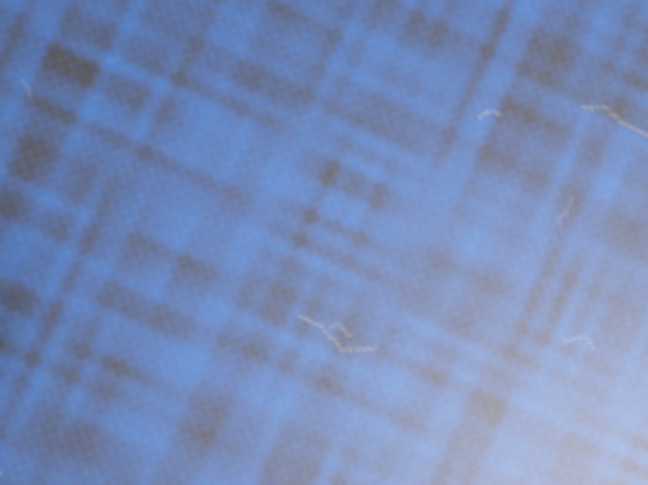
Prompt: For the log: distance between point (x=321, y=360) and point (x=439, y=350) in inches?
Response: 0.8in.

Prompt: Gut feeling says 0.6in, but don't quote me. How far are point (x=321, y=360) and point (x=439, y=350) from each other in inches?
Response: 0.8in.

